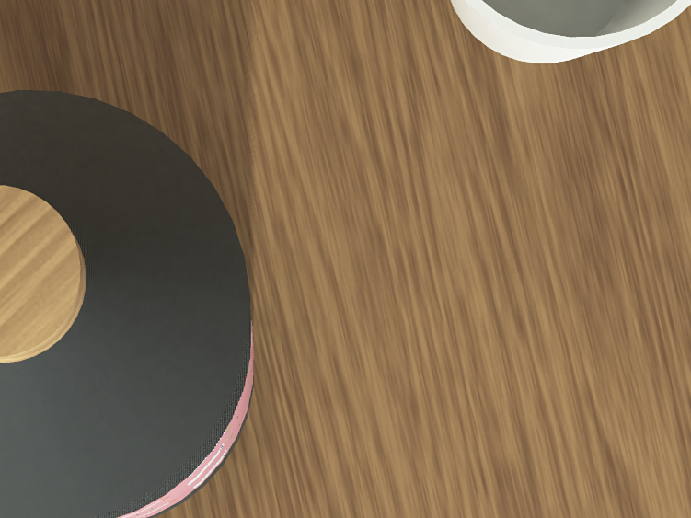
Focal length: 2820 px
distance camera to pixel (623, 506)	79.7 cm
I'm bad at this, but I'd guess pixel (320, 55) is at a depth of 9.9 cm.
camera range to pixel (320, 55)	80.7 cm
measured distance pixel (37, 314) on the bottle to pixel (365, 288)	32 cm
